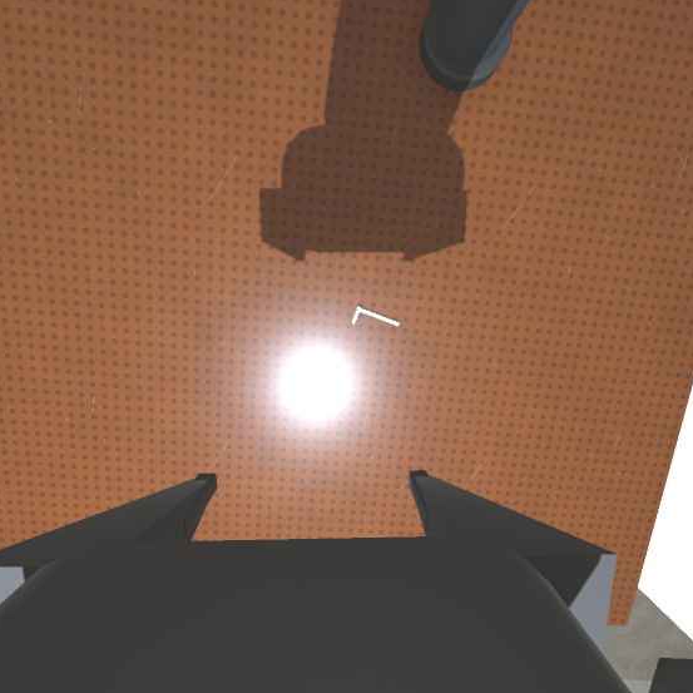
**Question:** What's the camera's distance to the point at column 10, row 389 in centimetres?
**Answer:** 37.7 cm.

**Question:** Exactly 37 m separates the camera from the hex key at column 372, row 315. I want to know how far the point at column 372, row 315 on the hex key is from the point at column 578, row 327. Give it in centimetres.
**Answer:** I'd say 25.3 cm.

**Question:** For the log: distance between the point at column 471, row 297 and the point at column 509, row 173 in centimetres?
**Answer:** My estimate is 14.1 cm.

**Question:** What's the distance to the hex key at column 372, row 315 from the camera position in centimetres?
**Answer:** It looks closer to 37.2 cm, so I'd double-check that 37 m.

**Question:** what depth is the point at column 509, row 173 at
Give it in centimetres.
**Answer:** About 35.7 cm.

